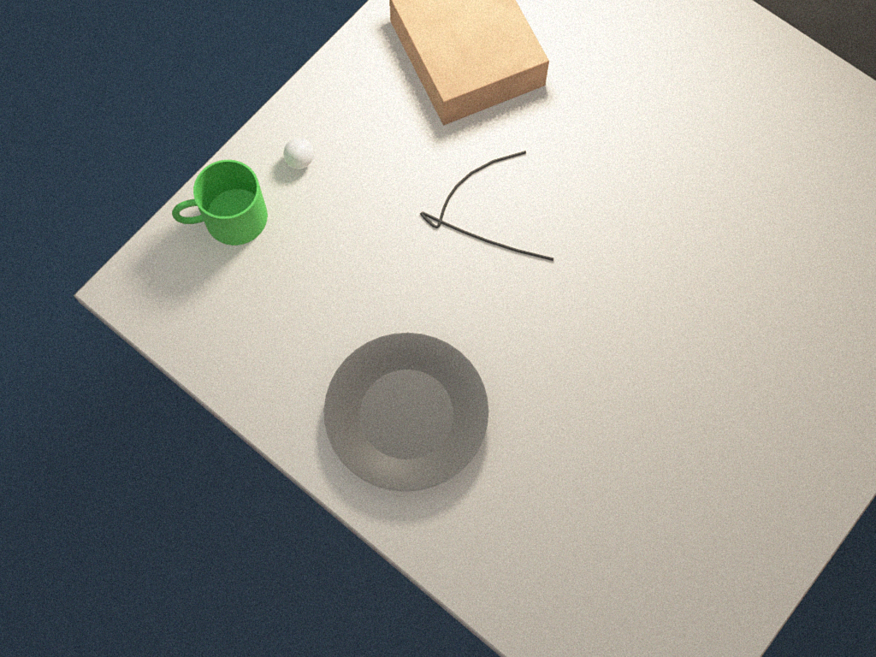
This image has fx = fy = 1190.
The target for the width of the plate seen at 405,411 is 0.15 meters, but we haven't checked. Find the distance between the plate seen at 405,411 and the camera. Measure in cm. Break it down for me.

Real size ≈ 21.1 cm
Edge pixels: (324, 412), (488, 412)
Size in the image = 488 - 324 = 164 px
Distance = focal length × real size / size in the image = 1190 × 21.1 / 164 = 153.1 cm
